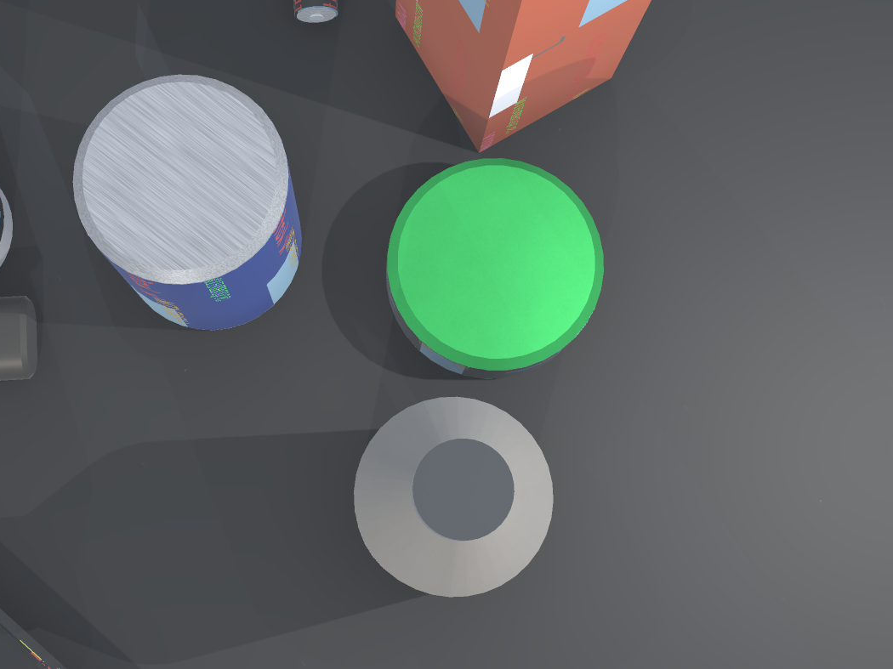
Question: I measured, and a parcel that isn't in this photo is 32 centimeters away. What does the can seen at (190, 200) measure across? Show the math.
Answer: Depth: about 49.2 cm
Edge pixels: (116, 269), (276, 129)
Apparent span = sqrt((276 - 116)^2 + (269 - 129)^2) = 213 px
Focal length: about 1440 px
True span = depth * apparent span / focal length = 49.2 * 213 / 1440 = 7.3 cm
